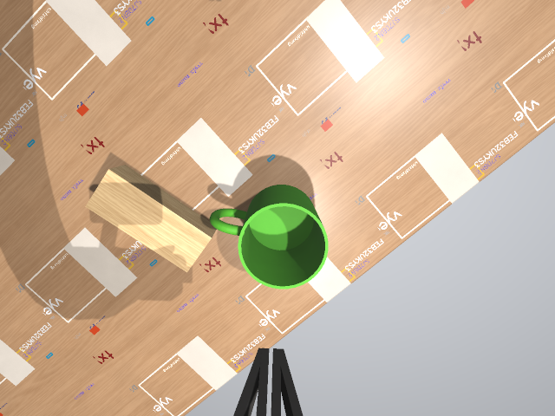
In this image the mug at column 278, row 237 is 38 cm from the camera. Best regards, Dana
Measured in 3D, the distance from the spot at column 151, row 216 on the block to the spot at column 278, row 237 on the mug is 13 cm.
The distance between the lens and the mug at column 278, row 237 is 38 cm.
